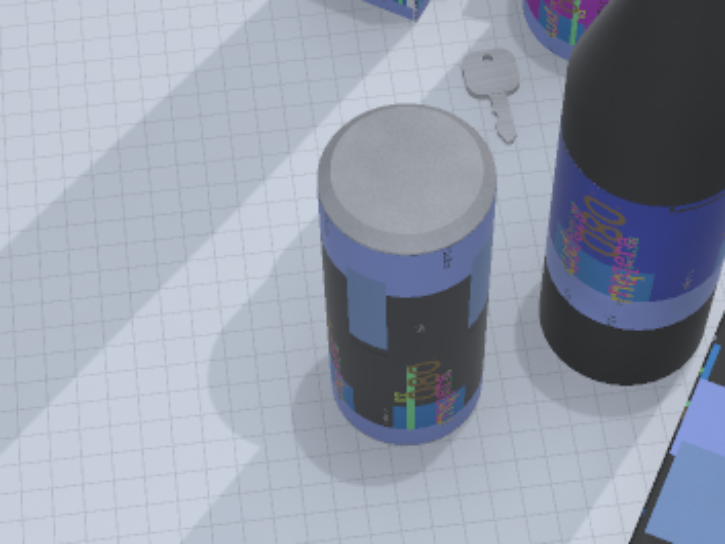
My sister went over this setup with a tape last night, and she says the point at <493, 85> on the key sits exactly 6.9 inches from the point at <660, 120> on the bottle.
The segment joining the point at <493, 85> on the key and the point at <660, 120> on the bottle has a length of 6.9 inches.
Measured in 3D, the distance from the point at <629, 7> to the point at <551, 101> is 7.1 inches.
